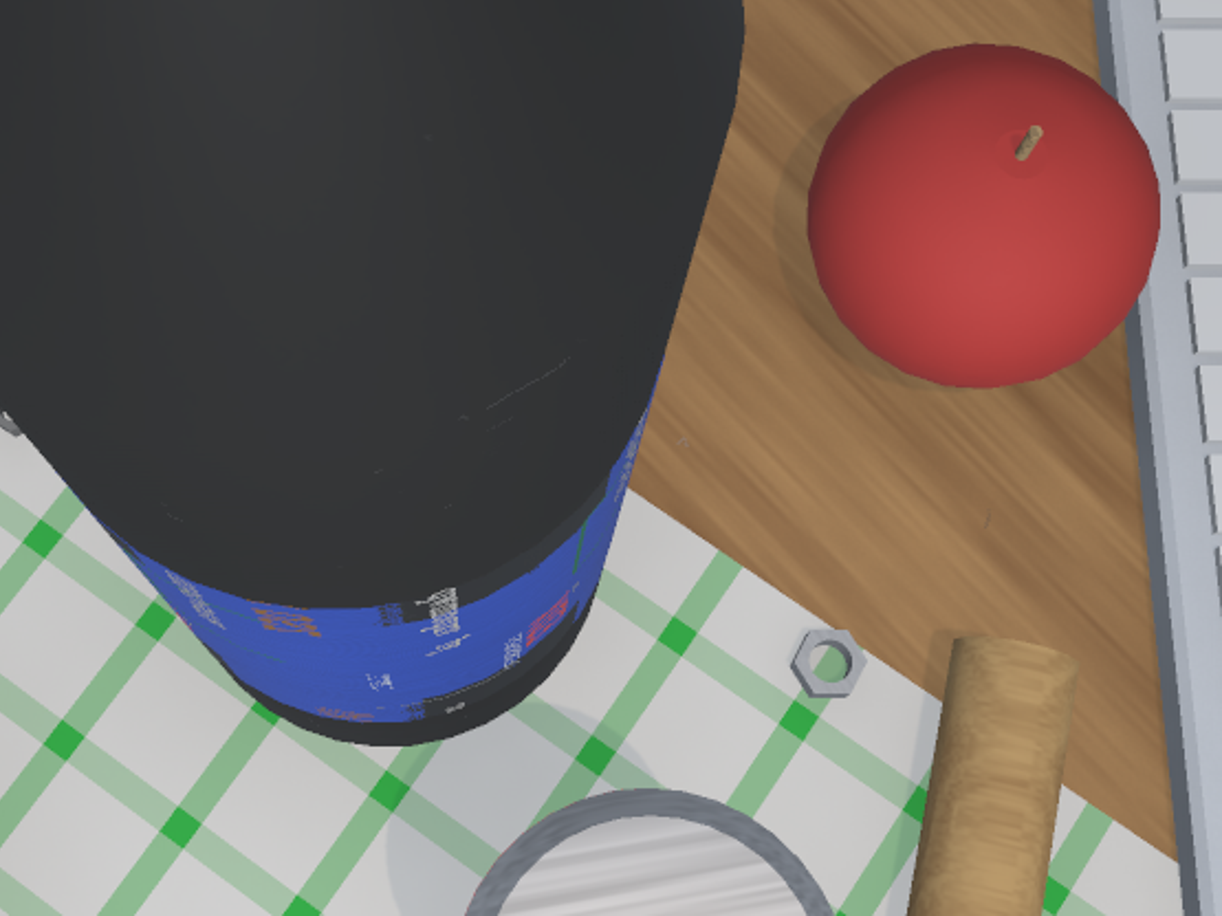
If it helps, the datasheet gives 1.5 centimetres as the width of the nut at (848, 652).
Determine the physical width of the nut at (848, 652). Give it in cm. 1.5 centimetres
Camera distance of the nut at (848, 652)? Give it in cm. 40.9 centimetres
